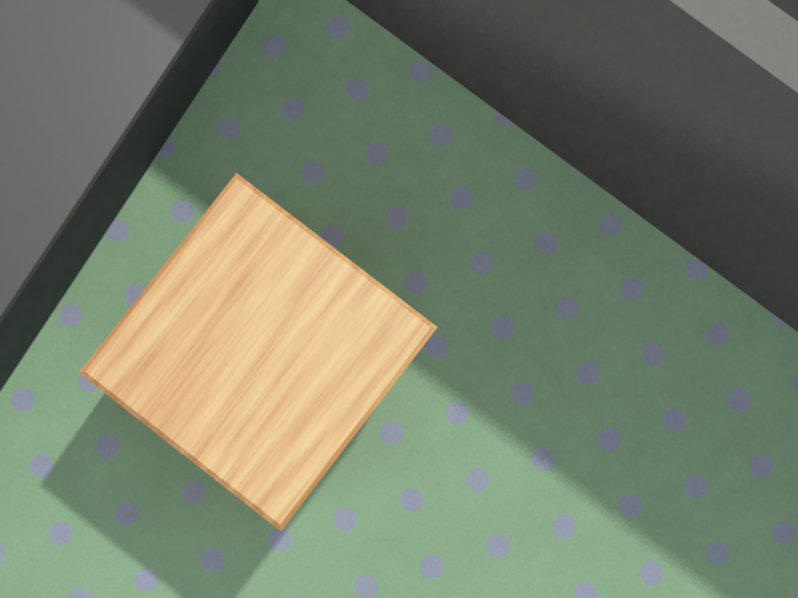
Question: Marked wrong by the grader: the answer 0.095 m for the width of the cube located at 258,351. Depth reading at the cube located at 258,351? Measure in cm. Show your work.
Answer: True span ≈ 5.5 cm
Edge pixels: (158, 273), (358, 428)
Span in pixels = √((358 - 158)² + (428 - 273)²) = 253 px
Focal length ≈ 1320 px
Distance from the camera = focal length × true span / span in pixels = 1320 × 5.5 / 253 = 28.7 cm
